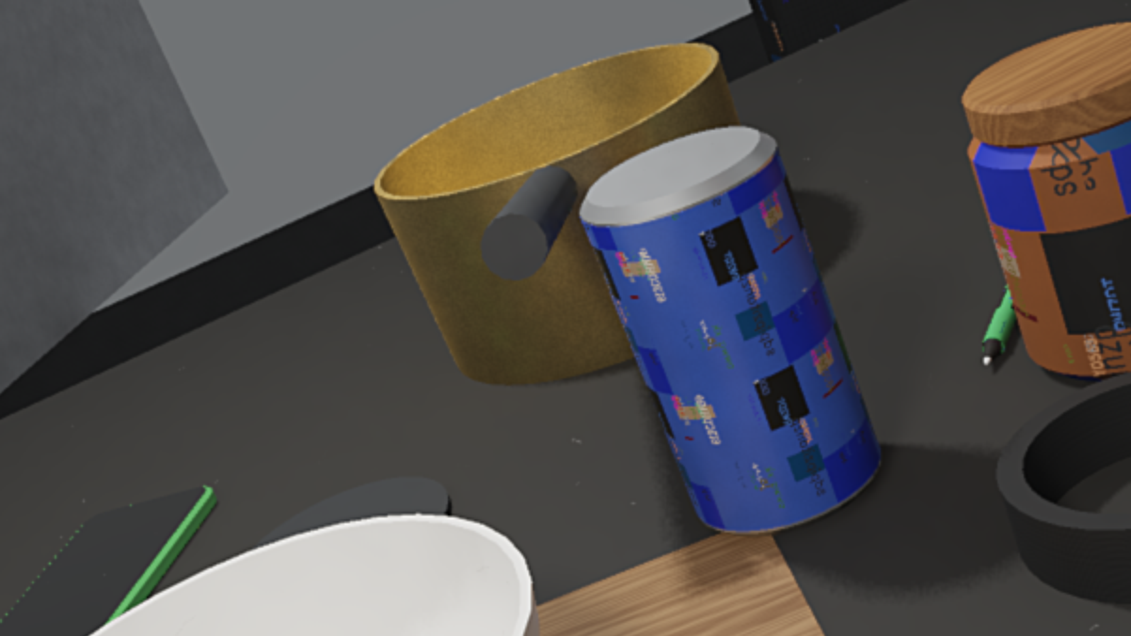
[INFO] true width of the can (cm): 6
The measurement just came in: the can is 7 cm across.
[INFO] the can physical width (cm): 7
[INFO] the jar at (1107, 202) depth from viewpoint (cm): 60
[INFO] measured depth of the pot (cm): 97
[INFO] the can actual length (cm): 15
